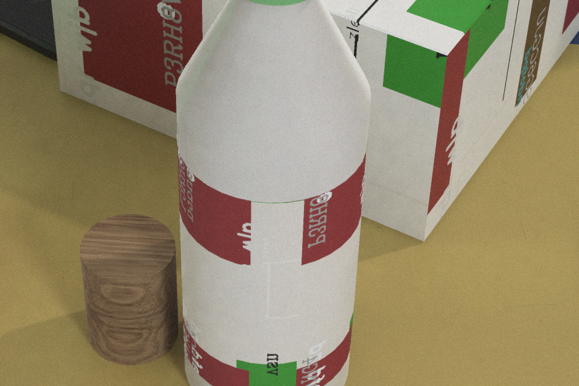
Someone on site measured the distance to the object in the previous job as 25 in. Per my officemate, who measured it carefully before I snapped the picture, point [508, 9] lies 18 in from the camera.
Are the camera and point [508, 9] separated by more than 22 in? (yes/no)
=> no
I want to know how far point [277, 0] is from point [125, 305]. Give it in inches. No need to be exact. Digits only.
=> 5
